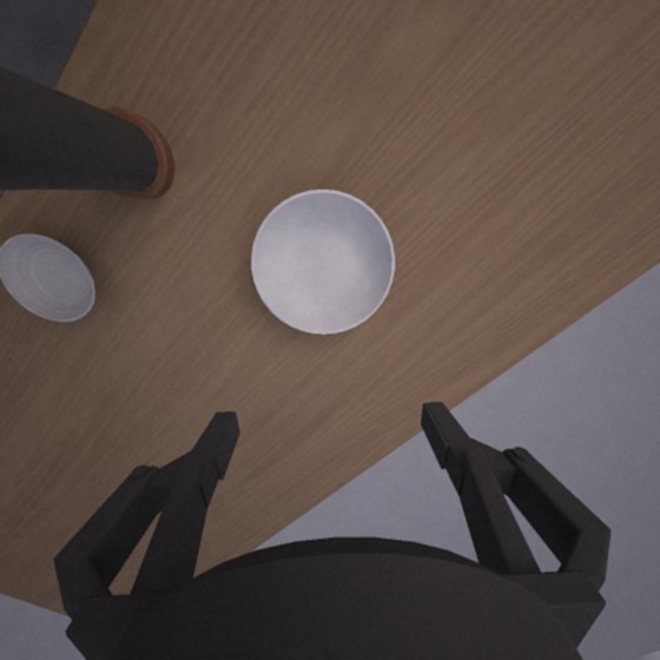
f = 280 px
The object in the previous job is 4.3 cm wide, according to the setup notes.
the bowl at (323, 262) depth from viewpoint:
38 cm
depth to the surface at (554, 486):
8.1 cm
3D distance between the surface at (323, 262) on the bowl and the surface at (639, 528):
269 cm
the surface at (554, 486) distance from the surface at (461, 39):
41.6 cm
